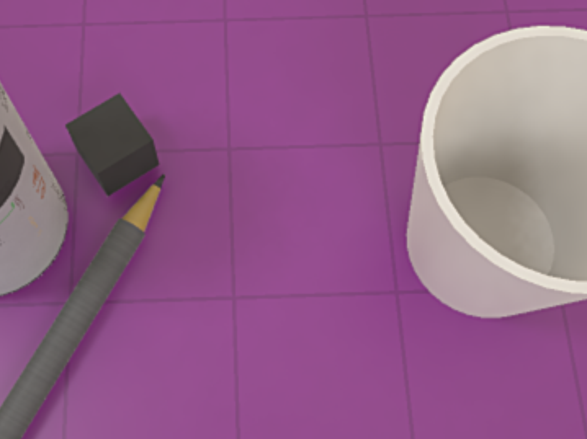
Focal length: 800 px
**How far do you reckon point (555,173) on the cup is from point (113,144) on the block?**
14.8 centimetres

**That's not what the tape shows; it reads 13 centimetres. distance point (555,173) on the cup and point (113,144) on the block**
13 centimetres

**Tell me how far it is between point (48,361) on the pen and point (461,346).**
11.9 centimetres

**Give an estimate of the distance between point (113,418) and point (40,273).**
4.7 centimetres

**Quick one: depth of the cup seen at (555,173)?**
24 centimetres

